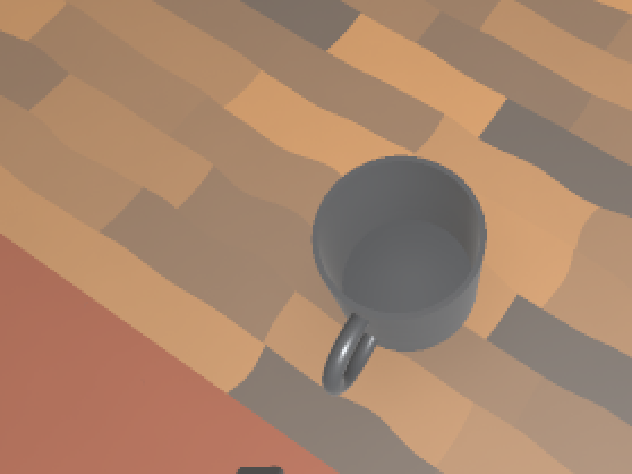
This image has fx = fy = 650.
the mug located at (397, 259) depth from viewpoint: 39 centimeters
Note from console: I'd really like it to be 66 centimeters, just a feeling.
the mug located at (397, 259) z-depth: 39 centimeters
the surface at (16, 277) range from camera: 44 centimeters
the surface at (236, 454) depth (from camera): 38 centimeters
